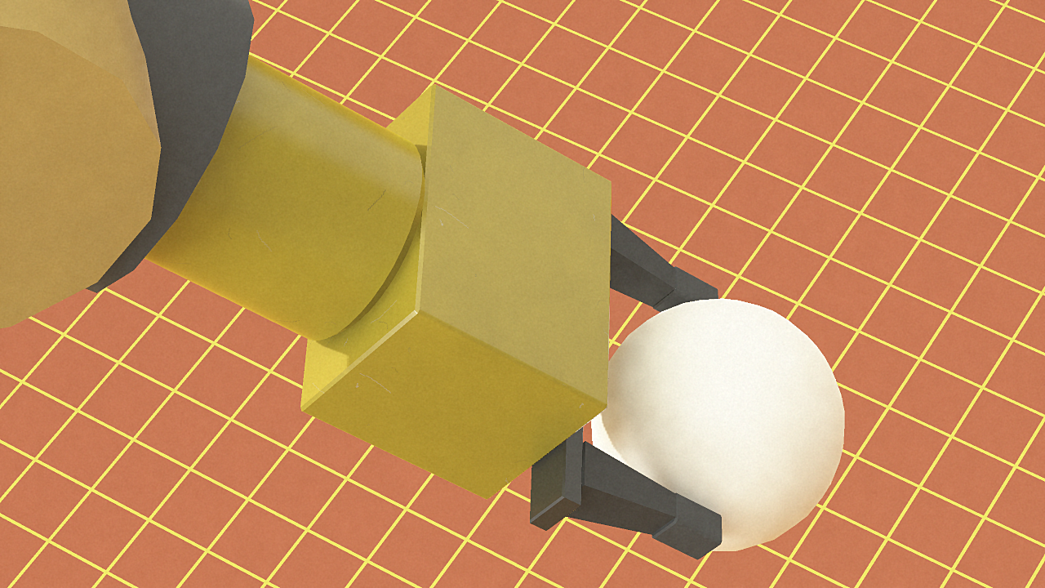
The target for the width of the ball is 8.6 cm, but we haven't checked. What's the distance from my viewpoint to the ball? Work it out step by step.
Actual size ≈ 6.5 cm
Edges: (633, 330), (821, 498)
Apparent size = sqrt((821 - 633)^2 + (498 - 330)^2) = 252 px
Focal length ≈ 2870 px
Depth = focal length * actual size / apparent size = 2870 * 6.5 / 252 = 74.0 cm
